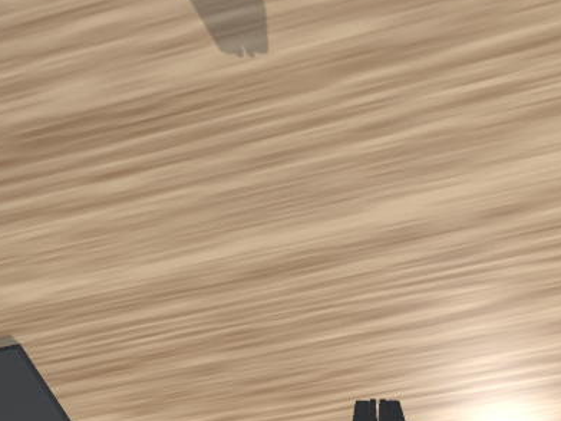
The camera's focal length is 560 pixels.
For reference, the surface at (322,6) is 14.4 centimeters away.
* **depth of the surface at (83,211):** 18.5 centimeters.
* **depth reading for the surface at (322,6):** 14.4 centimeters.
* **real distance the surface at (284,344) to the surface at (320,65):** 10.3 centimeters.
